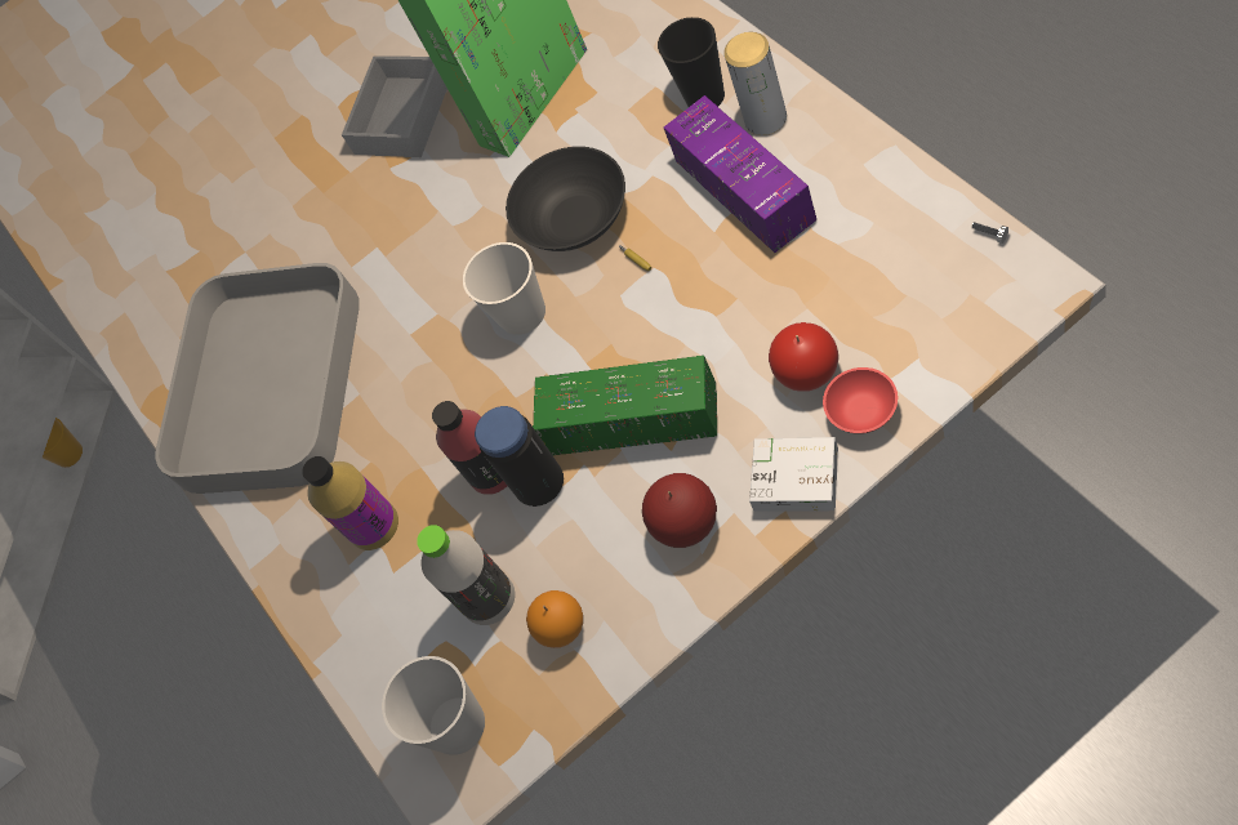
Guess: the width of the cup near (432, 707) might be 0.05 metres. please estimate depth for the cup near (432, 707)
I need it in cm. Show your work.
Actual size ~ 9.6 cm
Edges: (393, 732), (469, 687)
Size in pixels = sqrt((469 - 393)**2 + (732 - 687)**2) = 88 px
Focal length ~ 1440 px
Depth = focal length * actual size / size in pixels = 1440 * 9.6 / 88 = 157.1 cm
